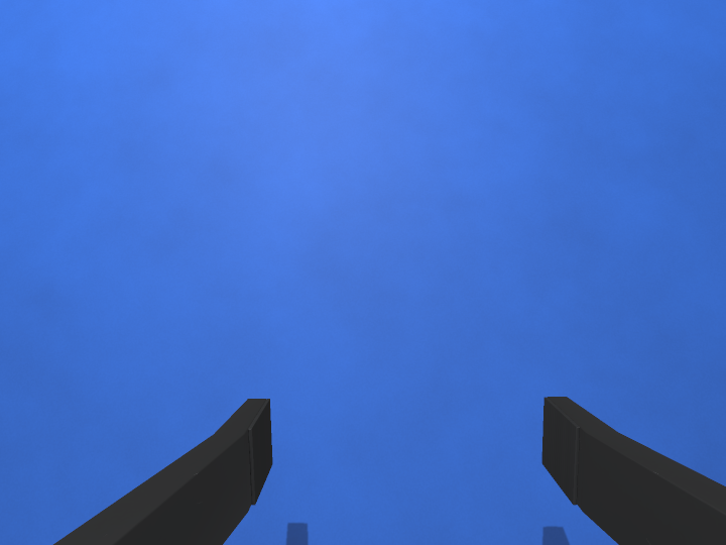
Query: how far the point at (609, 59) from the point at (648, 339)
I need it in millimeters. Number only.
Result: 147
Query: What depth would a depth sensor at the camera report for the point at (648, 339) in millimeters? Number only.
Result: 164
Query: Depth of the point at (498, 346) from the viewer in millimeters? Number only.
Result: 163
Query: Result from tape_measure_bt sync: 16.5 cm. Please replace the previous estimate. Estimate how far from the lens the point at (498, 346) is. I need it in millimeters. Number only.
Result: 165
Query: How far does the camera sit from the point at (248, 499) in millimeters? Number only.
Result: 96
